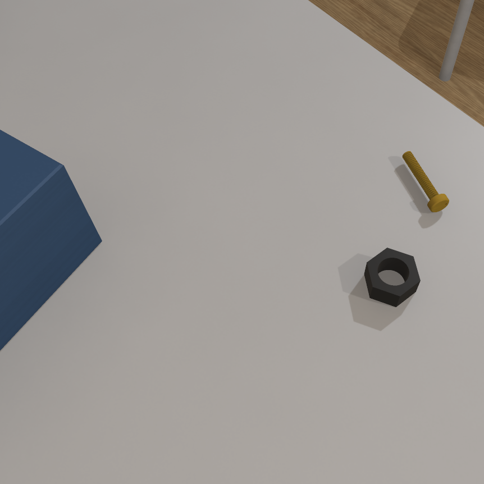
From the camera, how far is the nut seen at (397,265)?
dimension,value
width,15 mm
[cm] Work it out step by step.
Actual size = 1.5 cm (as stated)
Opposite edges: (365, 268), (418, 286)
Size in the image = sqrt((418 - 365)^2 + (286 - 268)^2) = 56 px
Focal length ≈ 600 px
Depth = focal length * actual size / size in the image = 600 * 1.5 / 56 = 16.1 cm
